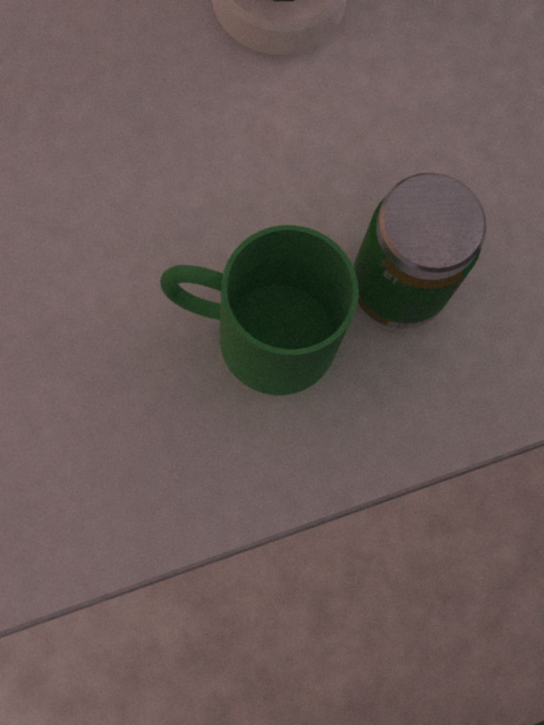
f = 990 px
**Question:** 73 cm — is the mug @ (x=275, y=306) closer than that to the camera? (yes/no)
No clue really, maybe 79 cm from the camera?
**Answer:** yes

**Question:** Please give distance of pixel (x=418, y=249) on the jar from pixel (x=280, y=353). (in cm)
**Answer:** 9 cm

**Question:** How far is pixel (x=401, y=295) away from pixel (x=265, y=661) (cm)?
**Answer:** 102 cm

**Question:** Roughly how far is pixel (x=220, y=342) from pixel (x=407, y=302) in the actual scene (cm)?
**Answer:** 12 cm

